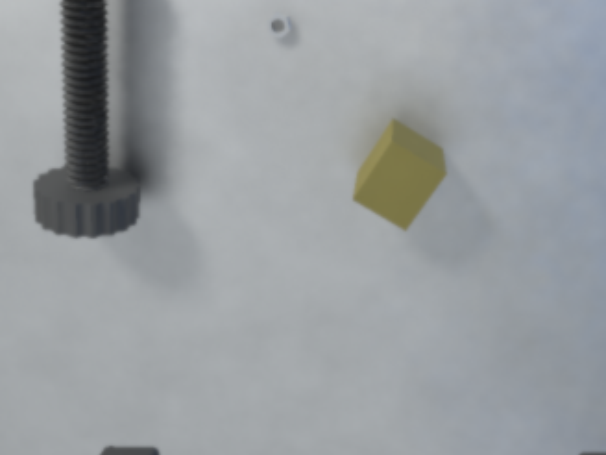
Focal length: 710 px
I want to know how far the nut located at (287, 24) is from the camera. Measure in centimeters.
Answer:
32.3 cm
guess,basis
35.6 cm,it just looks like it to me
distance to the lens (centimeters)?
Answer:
32.3 cm
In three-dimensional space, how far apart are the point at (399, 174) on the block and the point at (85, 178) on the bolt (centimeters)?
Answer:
14.5 cm
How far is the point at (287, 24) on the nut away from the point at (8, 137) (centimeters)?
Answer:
15.6 cm
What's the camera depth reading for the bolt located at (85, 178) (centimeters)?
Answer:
33.7 cm
